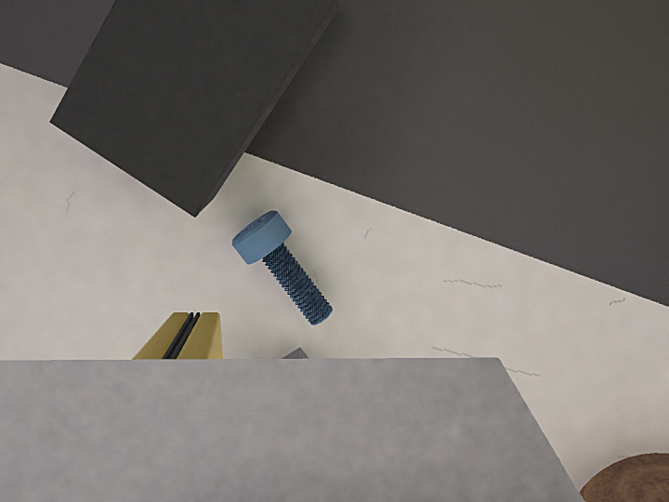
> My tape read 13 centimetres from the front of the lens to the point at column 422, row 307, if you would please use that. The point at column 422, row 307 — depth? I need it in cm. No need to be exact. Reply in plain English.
The camera is 13 centimetres from the point at column 422, row 307.
